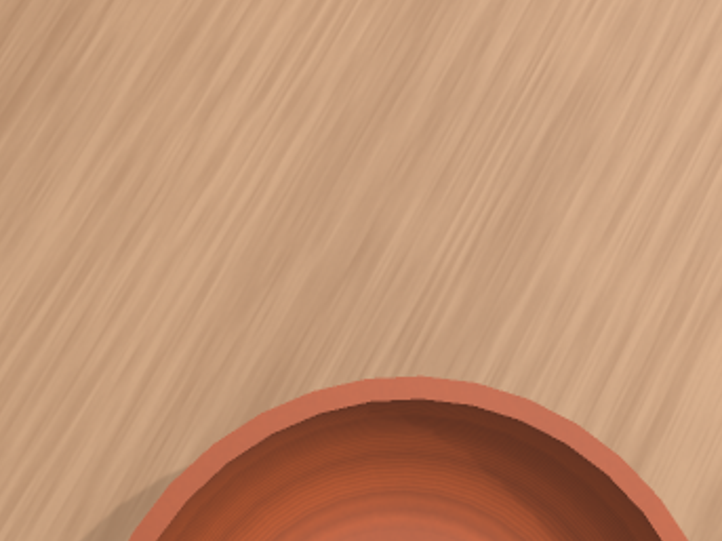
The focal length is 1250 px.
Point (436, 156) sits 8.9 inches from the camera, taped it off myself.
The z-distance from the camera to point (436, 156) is 8.9 inches.
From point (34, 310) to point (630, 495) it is 4.1 inches.
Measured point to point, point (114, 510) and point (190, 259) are 1.7 inches apart.
